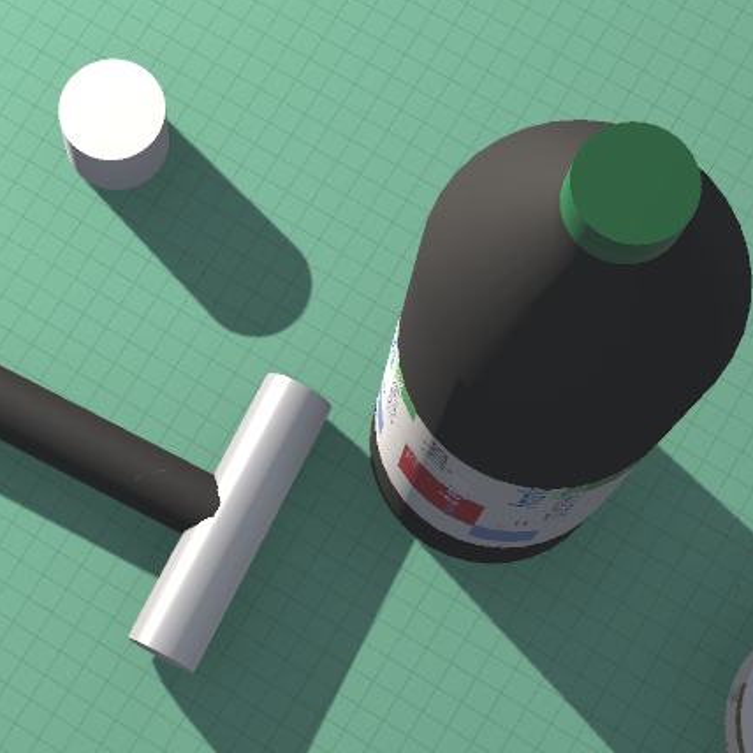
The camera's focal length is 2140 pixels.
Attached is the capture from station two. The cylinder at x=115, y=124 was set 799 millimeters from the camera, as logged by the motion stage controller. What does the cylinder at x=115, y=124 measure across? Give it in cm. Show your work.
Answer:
Depth = 79.9 cm (your figure)
Edges: (63, 137), (164, 112)
Size in the image = sqrt((164 - 63)^2 + (137 - 112)^2) = 104 px
True size = depth * size in the image / focal length = 79.9 * 104 / 2140 = 3.9 cm
